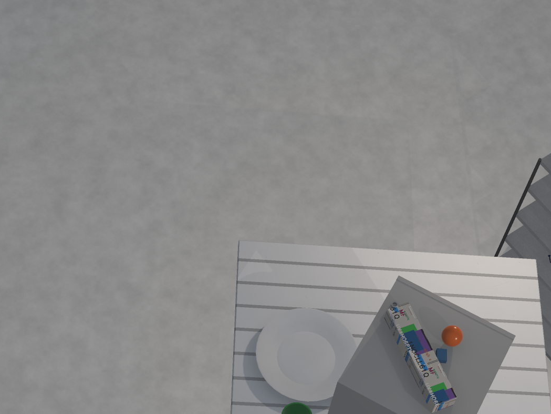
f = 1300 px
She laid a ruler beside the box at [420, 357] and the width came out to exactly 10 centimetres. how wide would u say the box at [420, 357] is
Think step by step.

Real span = 10.0 cm, as given
So the width is 10.0 cm.
